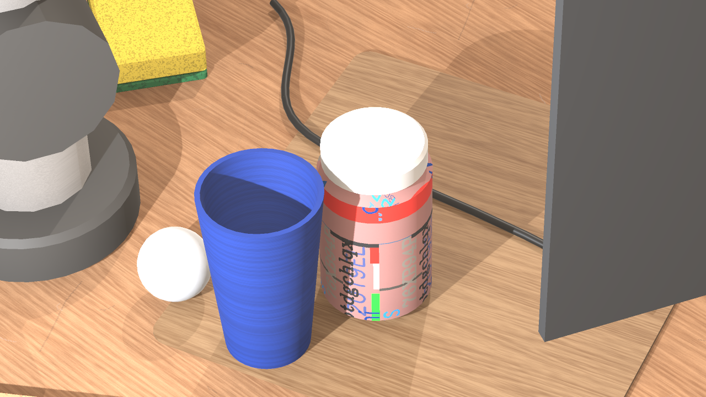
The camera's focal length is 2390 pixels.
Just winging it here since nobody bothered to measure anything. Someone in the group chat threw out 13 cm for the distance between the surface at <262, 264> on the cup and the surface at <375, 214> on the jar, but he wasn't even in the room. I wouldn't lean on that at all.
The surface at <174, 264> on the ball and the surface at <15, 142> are 11 cm apart.
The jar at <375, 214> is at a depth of 129 cm.
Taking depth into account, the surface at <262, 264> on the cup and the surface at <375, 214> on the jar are 7 cm apart.
